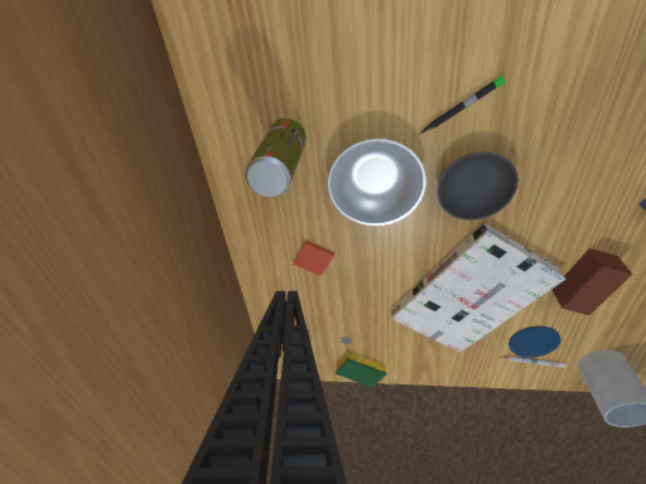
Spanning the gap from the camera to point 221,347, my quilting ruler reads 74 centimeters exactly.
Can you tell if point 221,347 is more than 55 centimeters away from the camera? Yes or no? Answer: Yes
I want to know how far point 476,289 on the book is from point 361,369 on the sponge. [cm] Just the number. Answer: 28
